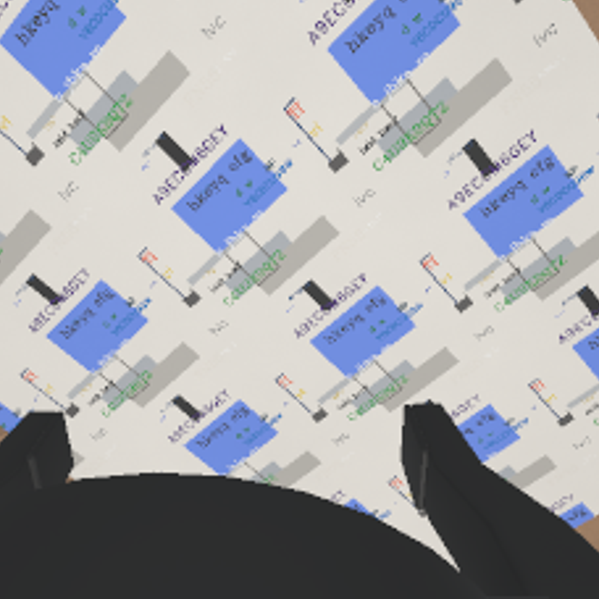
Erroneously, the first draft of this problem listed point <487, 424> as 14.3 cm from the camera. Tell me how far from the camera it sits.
19.9 cm
